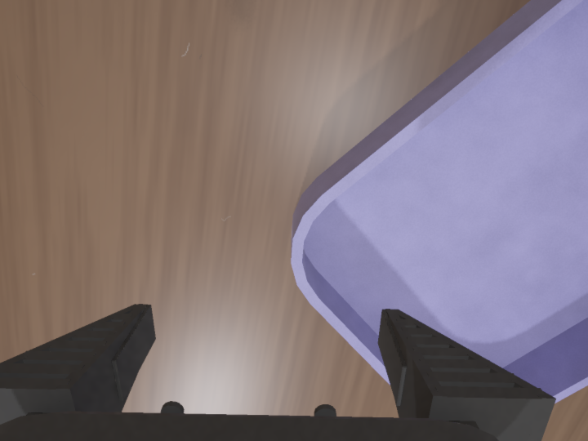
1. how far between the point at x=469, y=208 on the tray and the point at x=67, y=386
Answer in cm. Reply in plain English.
Roughly 20.3 centimetres.
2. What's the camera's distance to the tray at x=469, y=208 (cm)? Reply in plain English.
Looks like 21.4 centimetres.
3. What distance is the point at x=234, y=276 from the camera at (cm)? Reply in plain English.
That's 23.2 centimetres.
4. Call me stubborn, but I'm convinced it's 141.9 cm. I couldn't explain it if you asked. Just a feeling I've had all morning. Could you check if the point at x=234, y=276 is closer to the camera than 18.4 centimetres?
No.
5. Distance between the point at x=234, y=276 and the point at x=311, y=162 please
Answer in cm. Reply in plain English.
Close to 8.5 centimetres.
